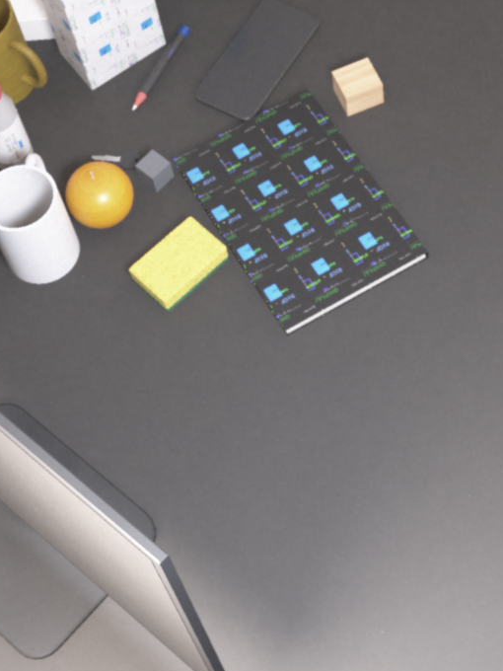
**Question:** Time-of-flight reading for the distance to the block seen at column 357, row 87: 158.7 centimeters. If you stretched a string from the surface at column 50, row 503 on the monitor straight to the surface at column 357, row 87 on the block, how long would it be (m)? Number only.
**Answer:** 0.673

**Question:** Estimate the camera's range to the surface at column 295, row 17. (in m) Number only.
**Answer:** 1.668

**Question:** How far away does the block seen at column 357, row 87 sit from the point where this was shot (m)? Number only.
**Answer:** 1.587

